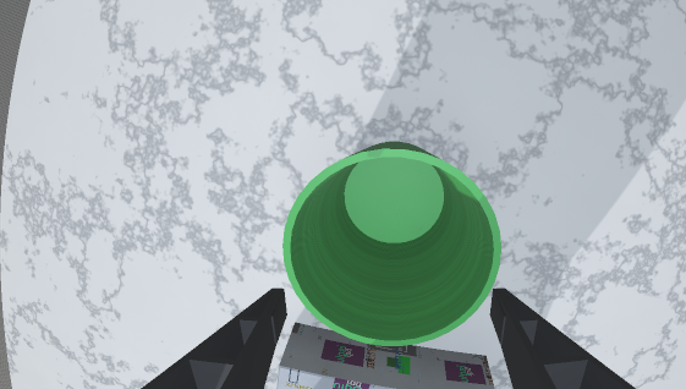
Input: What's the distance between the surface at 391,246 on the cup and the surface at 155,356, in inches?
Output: 7.7 inches.
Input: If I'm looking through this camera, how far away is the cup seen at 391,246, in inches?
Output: 9.6 inches.
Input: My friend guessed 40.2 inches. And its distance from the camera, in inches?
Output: 9.6 inches.
